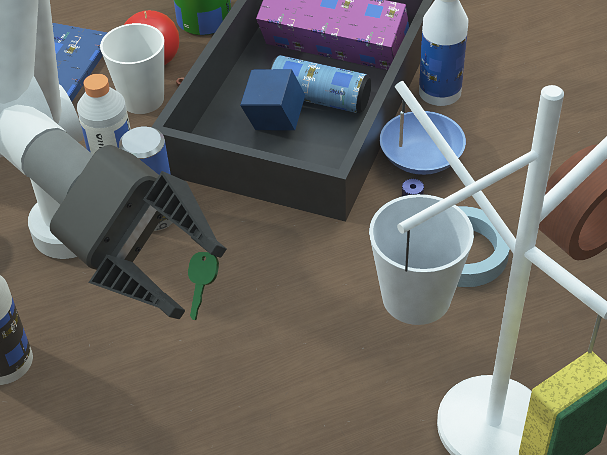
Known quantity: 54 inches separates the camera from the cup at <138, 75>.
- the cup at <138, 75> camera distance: 54 inches
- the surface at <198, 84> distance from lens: 54.4 inches
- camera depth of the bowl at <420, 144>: 54 inches
